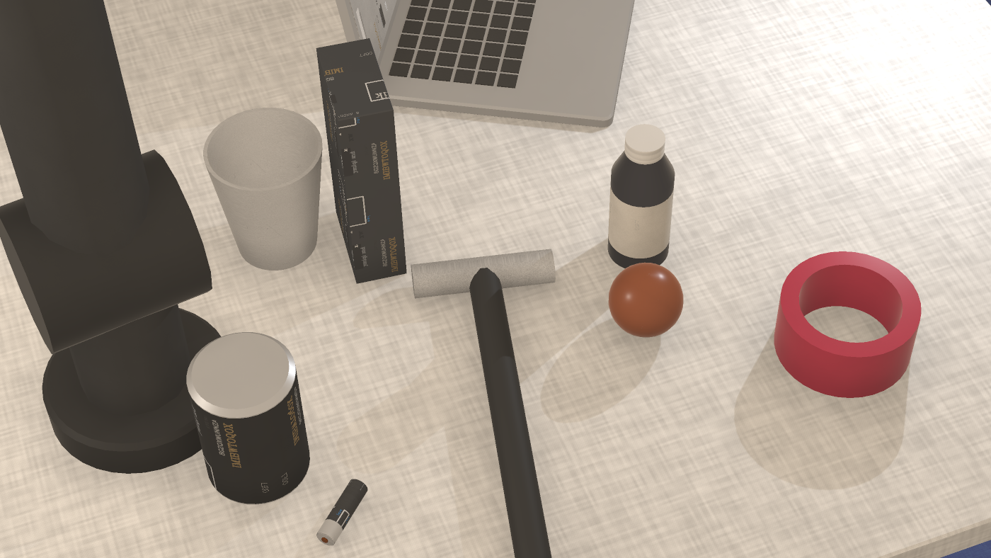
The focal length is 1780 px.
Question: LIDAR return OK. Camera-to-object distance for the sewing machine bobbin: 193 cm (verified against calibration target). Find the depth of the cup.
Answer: 141 cm.

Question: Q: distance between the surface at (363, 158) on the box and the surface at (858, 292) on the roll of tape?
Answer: 39 cm.

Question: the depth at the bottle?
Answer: 134 cm.

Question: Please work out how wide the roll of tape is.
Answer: 10 cm.

